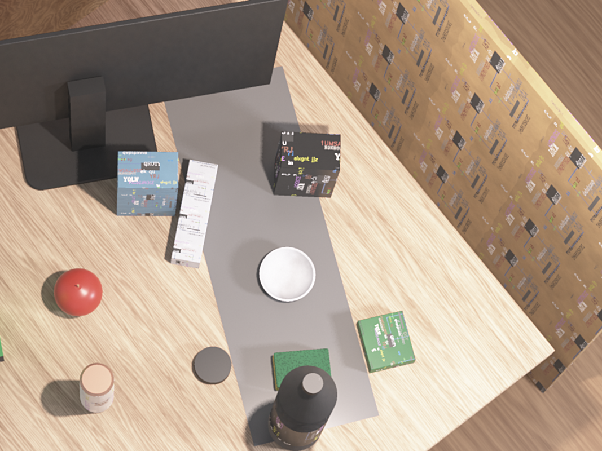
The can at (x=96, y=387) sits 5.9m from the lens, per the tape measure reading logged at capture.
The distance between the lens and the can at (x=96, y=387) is 5.9m.
